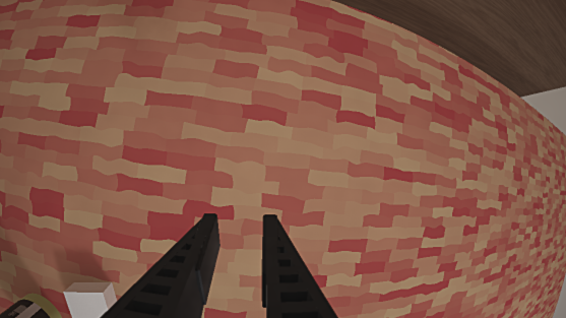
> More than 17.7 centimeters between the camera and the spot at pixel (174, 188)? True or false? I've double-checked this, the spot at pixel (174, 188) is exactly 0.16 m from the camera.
False
